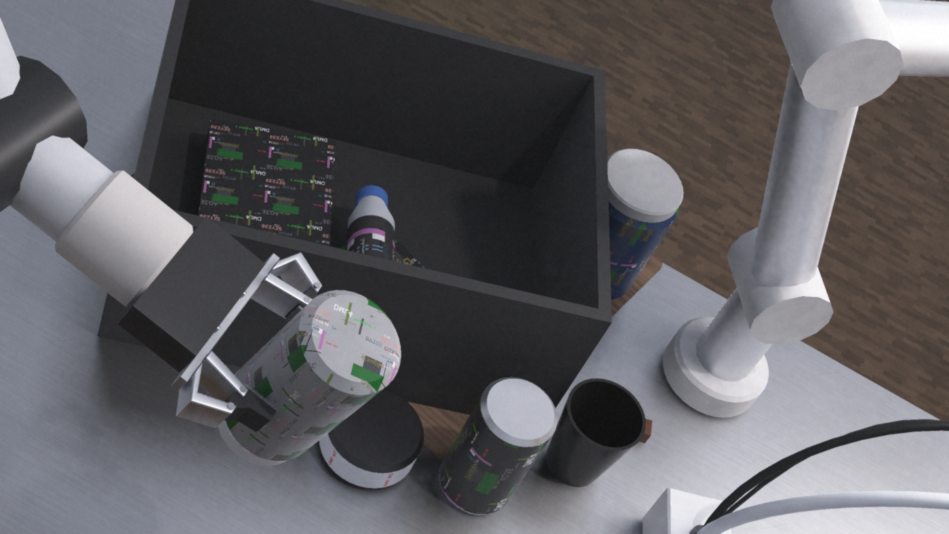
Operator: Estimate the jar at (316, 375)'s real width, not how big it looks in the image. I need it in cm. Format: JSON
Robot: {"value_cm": 7}
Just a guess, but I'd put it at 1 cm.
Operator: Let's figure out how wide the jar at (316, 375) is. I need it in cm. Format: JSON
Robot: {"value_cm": 7}
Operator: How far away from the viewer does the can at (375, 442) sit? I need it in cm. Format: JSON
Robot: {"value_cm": 133.2}
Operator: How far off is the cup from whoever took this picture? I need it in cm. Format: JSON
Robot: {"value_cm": 142.1}
